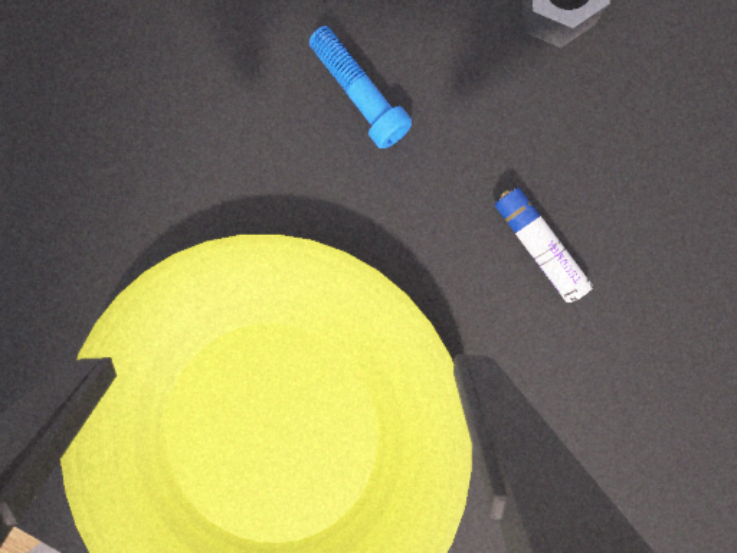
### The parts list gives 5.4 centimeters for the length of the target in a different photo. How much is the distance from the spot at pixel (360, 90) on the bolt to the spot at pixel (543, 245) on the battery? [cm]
~8.5 centimeters

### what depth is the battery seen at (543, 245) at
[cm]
~16.5 centimeters

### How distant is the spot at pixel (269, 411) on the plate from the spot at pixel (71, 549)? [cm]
~10 centimeters

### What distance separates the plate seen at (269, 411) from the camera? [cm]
~17.9 centimeters

